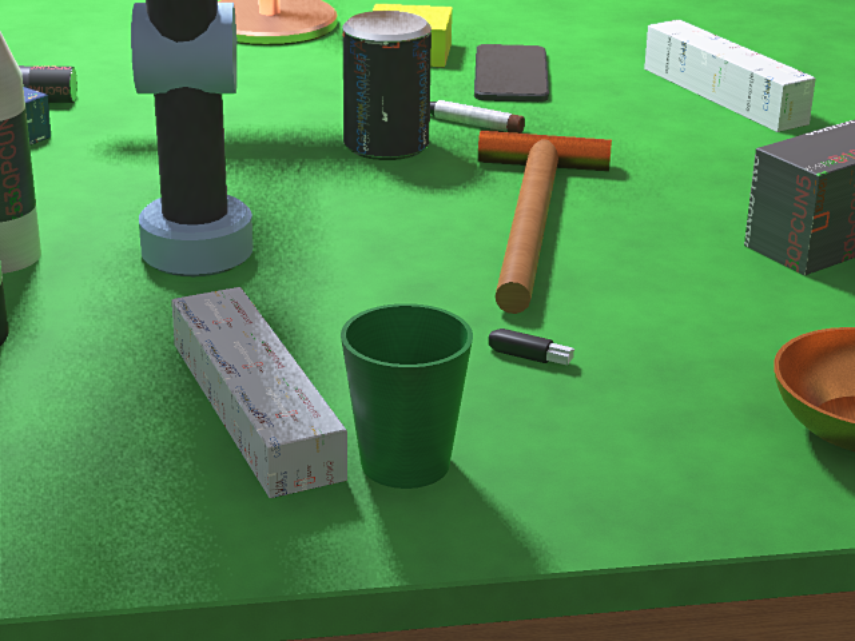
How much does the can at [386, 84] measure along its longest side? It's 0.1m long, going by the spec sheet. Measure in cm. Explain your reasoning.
Actual size = 10.0 cm, as given
No estimate is needed, so the answer is 10.0 cm.
